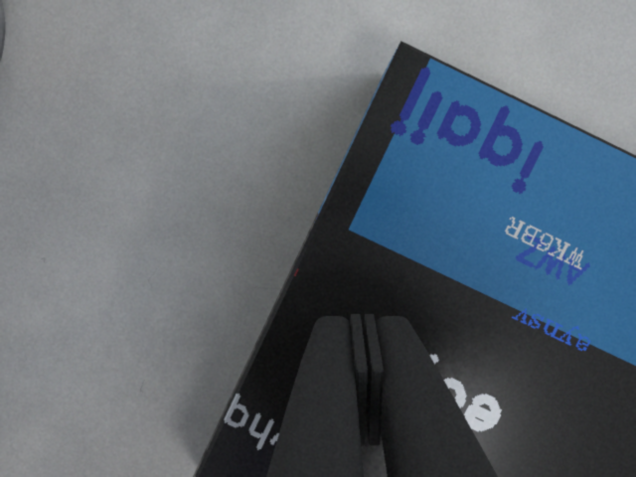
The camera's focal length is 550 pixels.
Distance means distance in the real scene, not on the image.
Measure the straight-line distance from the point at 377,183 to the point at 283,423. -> 2 inches.
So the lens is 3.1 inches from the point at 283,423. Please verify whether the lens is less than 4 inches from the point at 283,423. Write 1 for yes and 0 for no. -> 1
